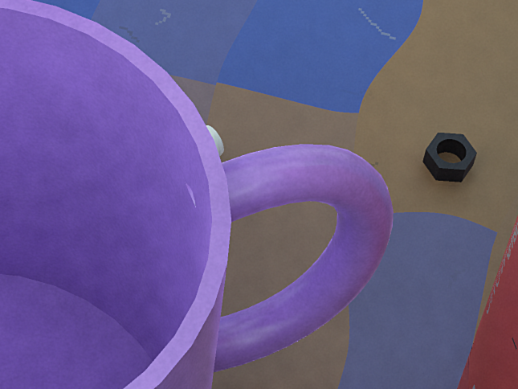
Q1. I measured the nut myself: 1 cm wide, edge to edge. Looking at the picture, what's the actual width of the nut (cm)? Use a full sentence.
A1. The span of the nut from edge to edge is 1 cm.

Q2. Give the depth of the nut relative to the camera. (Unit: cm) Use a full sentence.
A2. Seen from the camera, the nut lies at a depth of 39 cm.

